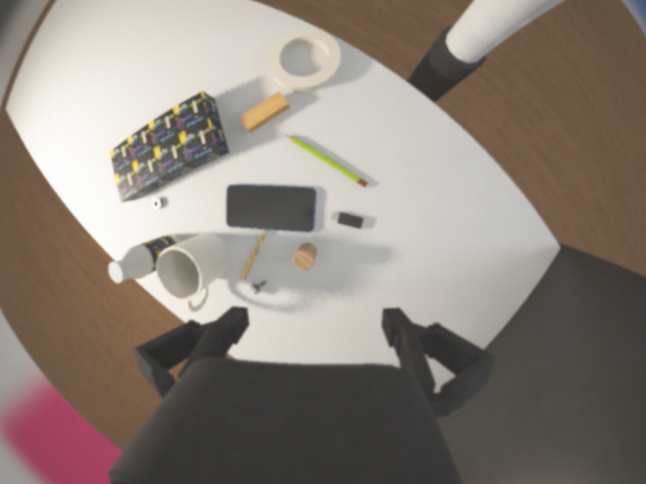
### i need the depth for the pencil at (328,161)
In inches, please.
around 15 inches

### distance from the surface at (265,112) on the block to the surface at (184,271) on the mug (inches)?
around 11 inches

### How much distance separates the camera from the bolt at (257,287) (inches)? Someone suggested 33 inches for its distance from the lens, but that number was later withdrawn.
around 17 inches

